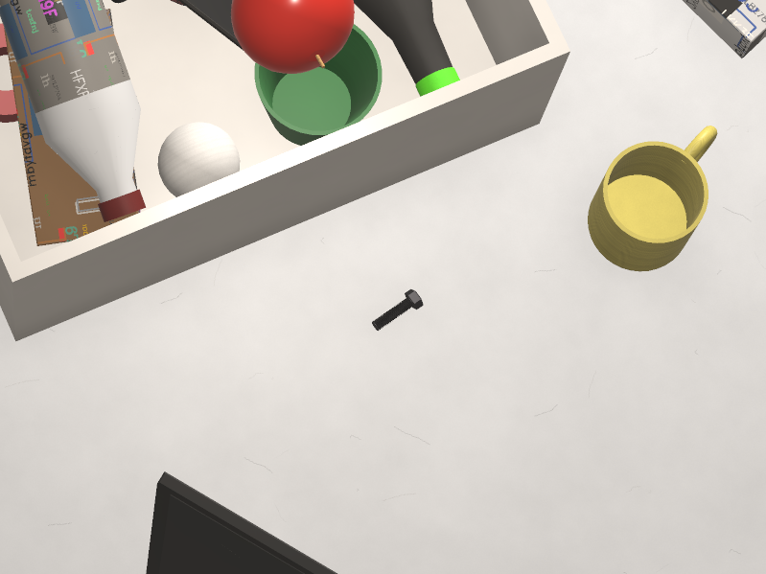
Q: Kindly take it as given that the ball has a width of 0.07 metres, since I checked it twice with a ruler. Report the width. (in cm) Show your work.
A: Physical size ≈ 7.0 cm (given)
No estimate is needed, so the answer is 7.0 cm.
